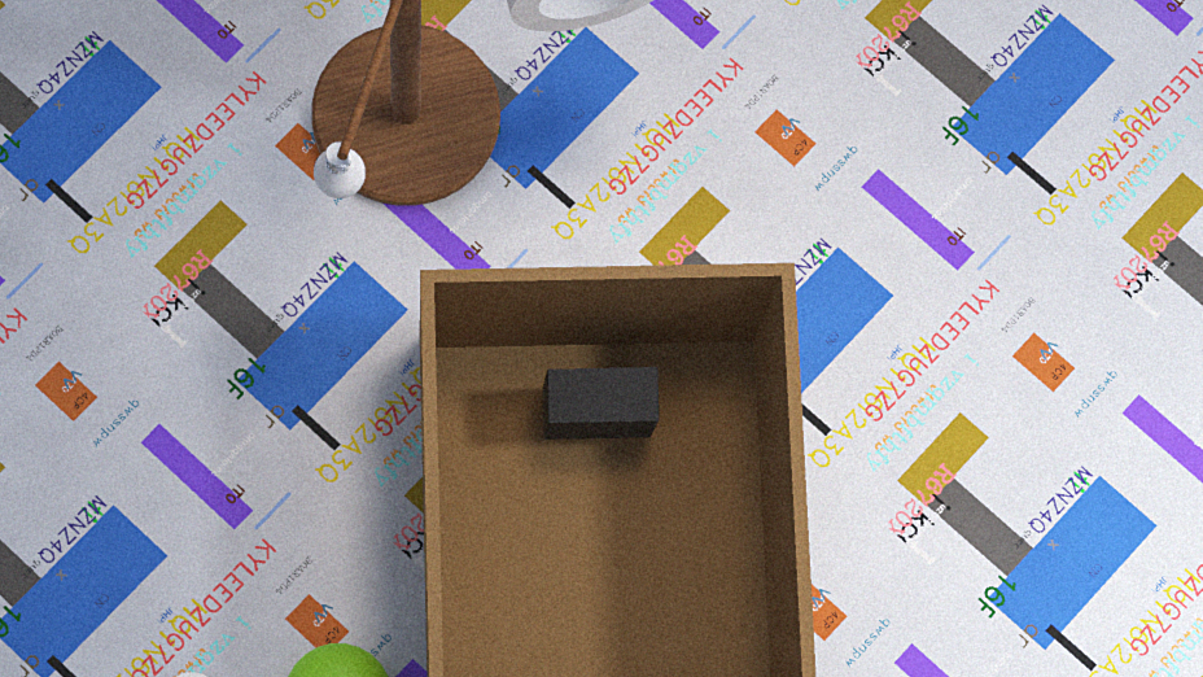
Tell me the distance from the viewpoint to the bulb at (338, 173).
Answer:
1.89 m
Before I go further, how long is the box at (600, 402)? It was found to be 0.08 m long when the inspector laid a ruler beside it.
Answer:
0.08 m
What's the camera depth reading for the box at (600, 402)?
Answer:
2.02 m
